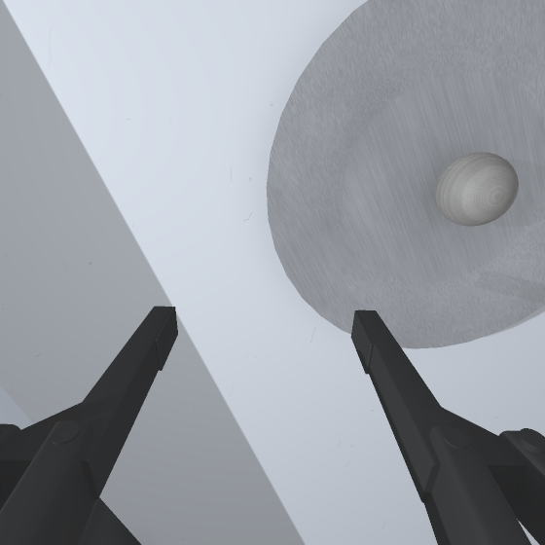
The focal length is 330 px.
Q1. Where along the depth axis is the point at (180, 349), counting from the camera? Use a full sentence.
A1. The point at (180, 349) sits 27 centimetres from the camera.

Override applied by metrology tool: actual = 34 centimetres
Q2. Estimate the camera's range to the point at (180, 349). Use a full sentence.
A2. The camera is separated from the point at (180, 349) by 34 centimetres.

